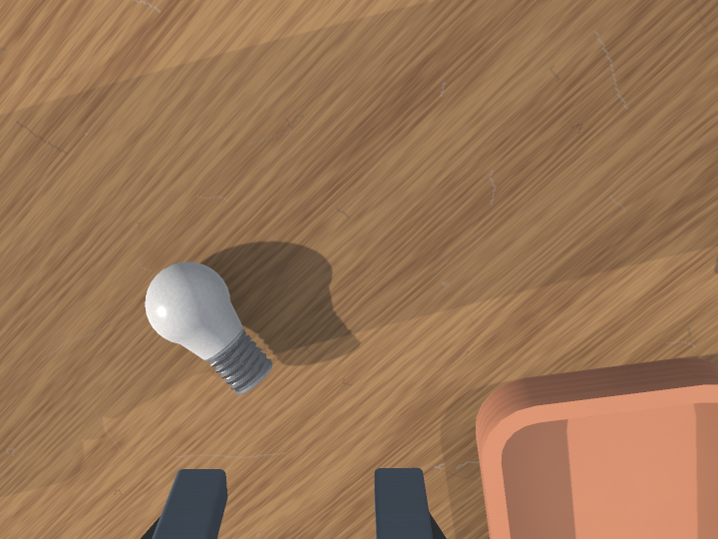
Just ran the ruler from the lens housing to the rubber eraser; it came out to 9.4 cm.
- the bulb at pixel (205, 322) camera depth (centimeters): 17.8
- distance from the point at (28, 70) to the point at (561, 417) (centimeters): 17.1
